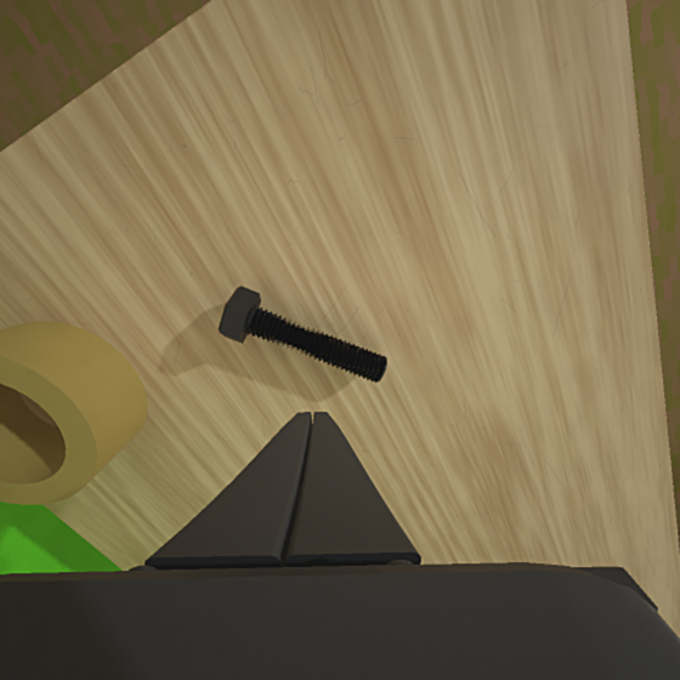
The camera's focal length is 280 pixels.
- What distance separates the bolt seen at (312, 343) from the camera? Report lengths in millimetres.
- 174 mm
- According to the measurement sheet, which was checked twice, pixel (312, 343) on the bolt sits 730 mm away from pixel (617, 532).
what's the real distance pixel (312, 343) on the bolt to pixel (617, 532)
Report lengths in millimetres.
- 730 mm
